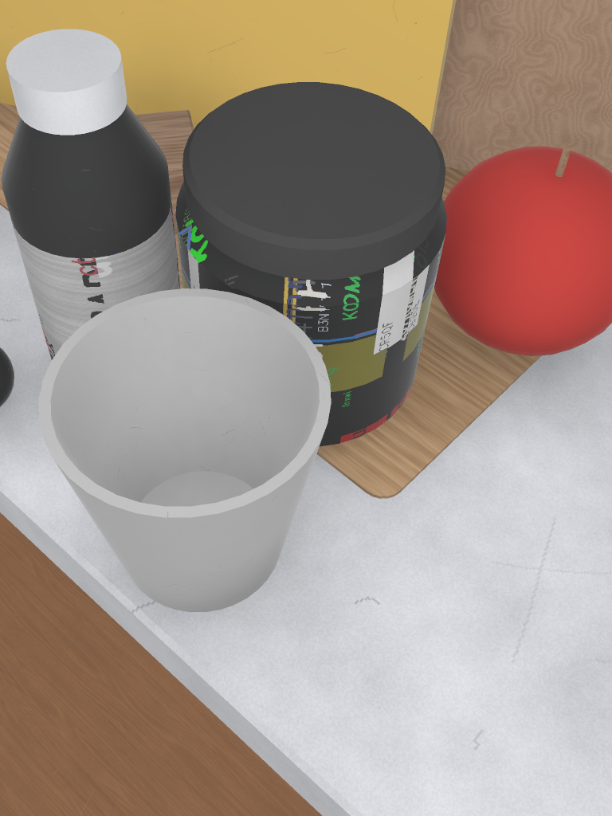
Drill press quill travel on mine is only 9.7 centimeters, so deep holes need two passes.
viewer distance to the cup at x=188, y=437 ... 29 centimeters
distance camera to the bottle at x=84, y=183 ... 24.8 centimeters
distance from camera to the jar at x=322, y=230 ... 24 centimeters
